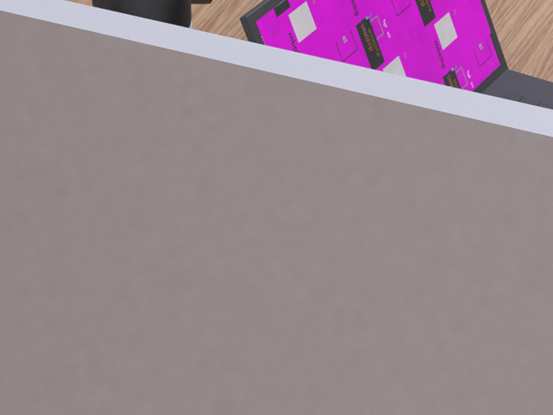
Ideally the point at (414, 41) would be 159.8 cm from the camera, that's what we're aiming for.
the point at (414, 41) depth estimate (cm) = 183
